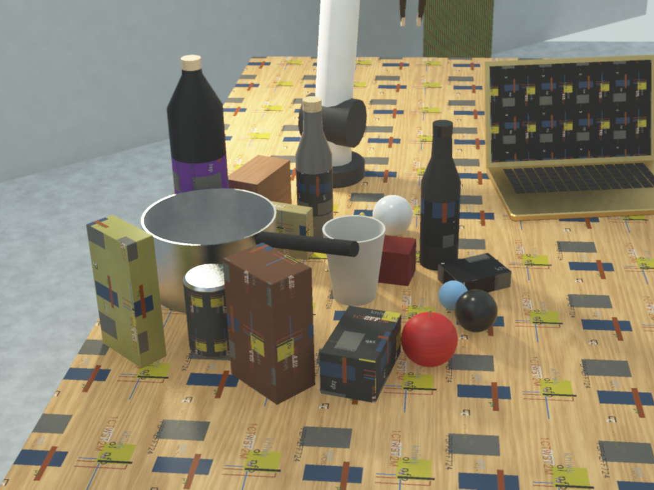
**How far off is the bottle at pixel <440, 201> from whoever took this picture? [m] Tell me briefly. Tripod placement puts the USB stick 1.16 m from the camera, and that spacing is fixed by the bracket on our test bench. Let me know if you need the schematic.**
Close to 1.54 m.

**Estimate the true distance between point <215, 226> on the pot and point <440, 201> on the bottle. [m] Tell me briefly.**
~0.36 m

